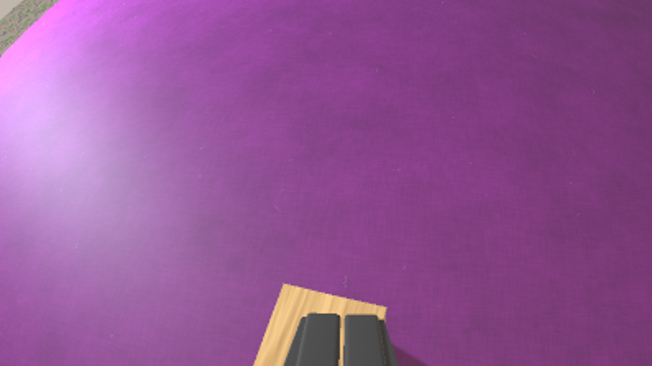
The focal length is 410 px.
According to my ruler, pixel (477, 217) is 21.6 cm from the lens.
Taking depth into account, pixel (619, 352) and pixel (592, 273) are 4.7 cm apart.
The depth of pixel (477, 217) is 21.6 cm.
